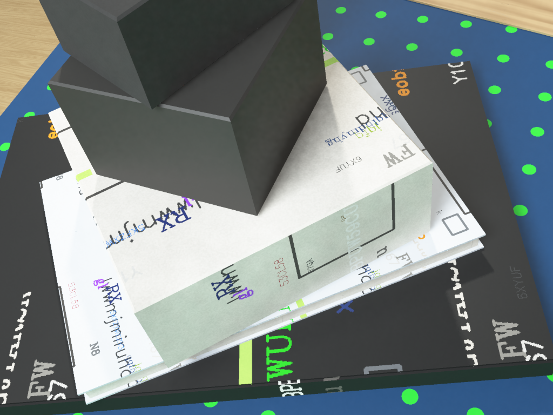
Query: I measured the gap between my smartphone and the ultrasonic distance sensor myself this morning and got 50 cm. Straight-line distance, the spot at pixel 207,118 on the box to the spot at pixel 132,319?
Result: Roughly 10.7 cm
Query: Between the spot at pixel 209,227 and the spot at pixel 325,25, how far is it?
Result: Roughly 20.9 cm
